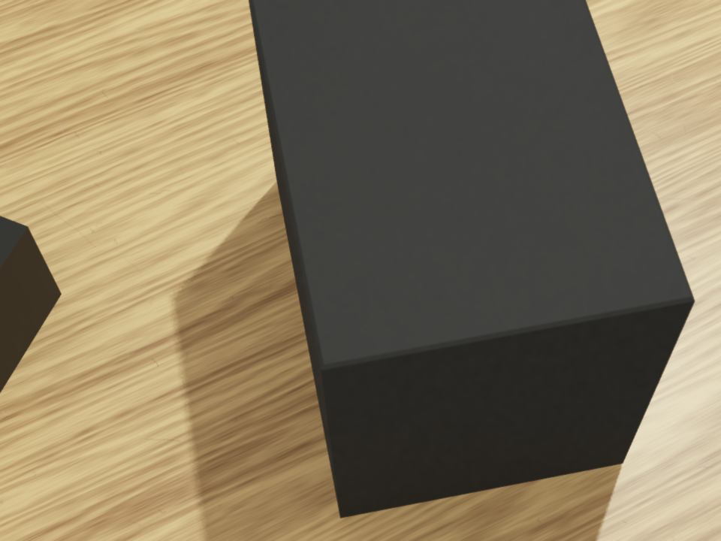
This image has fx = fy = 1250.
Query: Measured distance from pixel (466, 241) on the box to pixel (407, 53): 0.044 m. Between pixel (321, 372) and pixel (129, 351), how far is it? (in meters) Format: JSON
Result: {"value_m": 0.105}
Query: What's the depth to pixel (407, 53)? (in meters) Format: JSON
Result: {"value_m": 0.247}
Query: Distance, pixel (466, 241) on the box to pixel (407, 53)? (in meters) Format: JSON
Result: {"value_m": 0.044}
